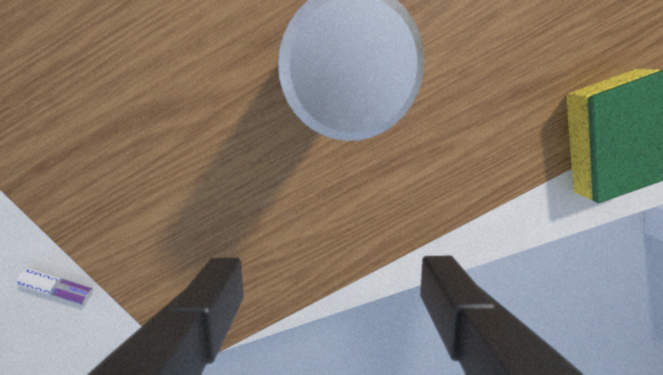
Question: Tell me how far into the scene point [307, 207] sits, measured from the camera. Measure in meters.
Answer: Around 0.279 metres.

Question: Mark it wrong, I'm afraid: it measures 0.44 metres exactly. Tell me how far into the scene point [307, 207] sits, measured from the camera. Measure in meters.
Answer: That's 0.44 metres.

